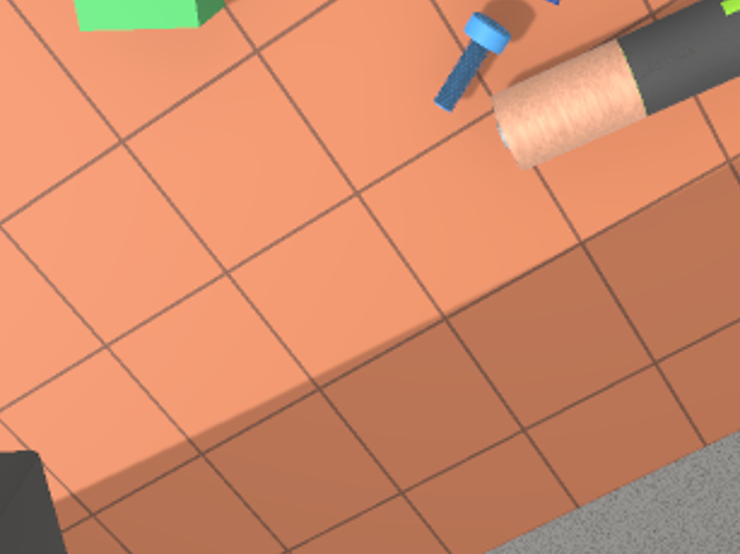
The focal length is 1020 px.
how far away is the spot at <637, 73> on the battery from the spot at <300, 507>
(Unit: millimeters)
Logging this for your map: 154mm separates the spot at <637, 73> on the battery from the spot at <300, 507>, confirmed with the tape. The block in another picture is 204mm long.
154
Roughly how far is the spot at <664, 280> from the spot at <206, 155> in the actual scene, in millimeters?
117
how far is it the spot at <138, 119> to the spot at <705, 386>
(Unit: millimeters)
159
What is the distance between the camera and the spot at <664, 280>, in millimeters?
252
